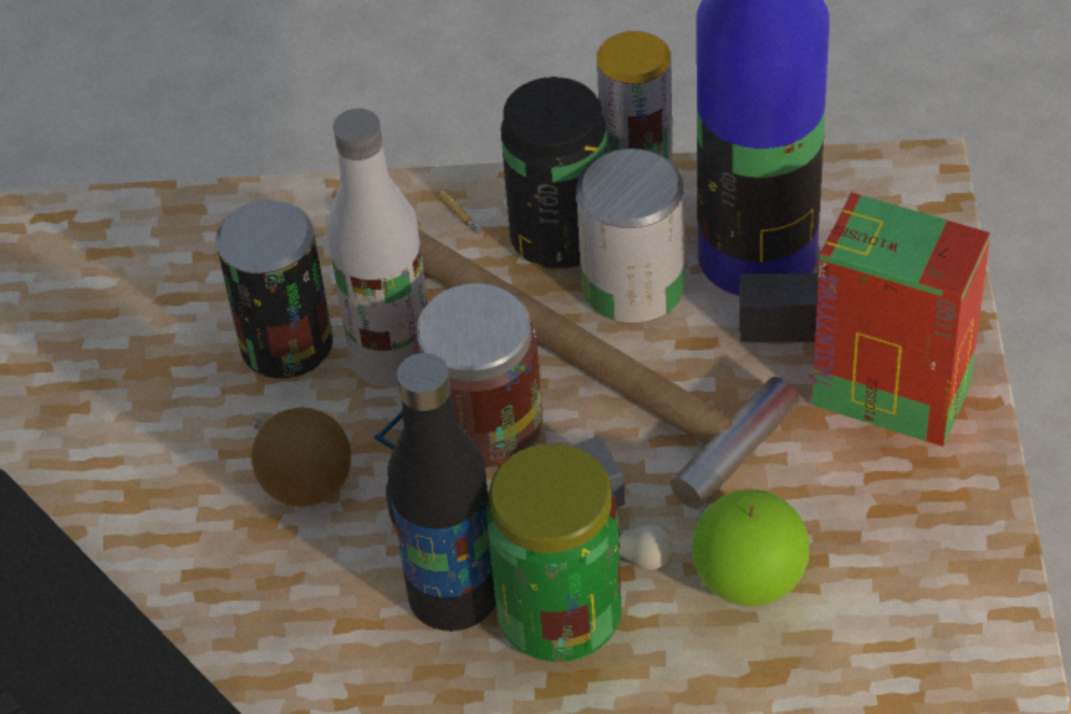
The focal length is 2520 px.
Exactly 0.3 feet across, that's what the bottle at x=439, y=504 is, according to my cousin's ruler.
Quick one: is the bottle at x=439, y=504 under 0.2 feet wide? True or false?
false
